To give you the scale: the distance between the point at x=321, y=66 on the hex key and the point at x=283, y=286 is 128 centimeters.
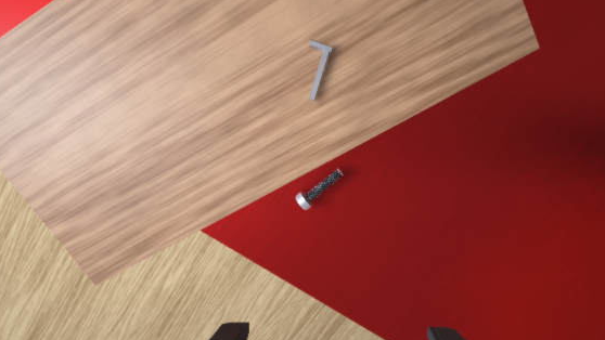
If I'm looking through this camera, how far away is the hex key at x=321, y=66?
29.3 centimeters
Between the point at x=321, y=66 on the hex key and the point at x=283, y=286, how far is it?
128 centimeters
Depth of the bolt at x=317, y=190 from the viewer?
31.6 centimeters
